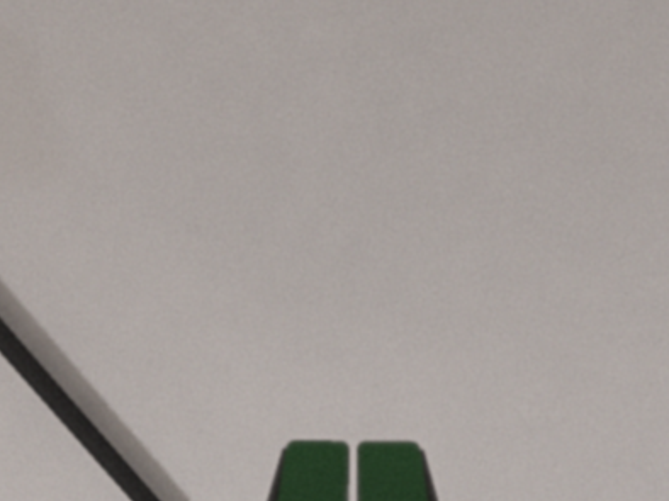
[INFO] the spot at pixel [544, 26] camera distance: 14cm
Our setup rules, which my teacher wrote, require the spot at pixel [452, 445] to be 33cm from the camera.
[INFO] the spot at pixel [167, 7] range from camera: 14cm
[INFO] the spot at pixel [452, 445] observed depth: 16cm
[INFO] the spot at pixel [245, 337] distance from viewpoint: 16cm
